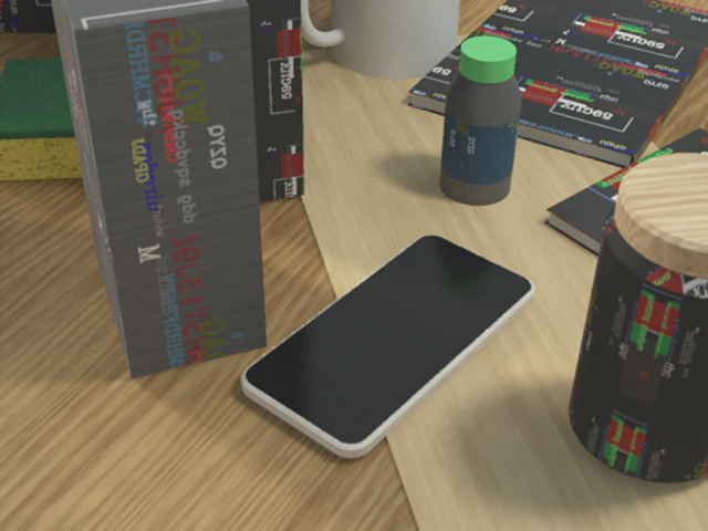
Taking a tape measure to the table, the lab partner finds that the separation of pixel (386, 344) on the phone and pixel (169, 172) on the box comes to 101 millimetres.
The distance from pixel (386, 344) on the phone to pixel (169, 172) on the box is 101 millimetres.
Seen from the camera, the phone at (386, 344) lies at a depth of 372 millimetres.
